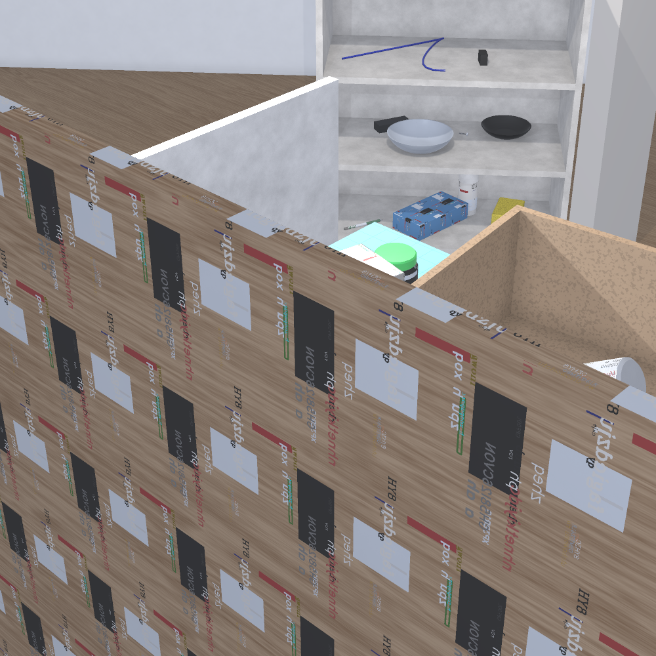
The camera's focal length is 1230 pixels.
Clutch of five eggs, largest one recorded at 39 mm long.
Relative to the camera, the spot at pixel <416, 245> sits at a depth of 1943 mm.
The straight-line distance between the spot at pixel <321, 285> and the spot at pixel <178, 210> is 143 mm.
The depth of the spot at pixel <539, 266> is 1700 mm.
